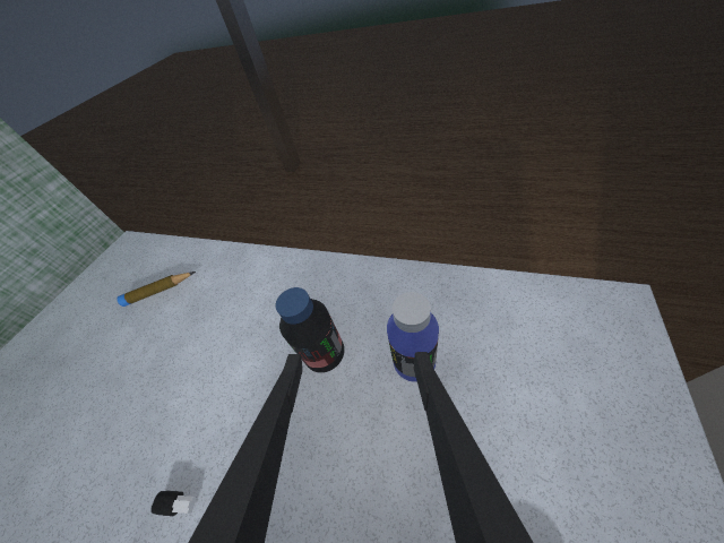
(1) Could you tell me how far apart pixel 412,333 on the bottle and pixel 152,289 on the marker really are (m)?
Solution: 0.397 m.
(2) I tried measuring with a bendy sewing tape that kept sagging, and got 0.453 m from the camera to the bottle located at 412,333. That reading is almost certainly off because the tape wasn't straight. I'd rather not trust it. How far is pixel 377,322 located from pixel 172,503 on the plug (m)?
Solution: 0.249 m.
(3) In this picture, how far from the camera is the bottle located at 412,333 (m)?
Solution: 0.231 m.
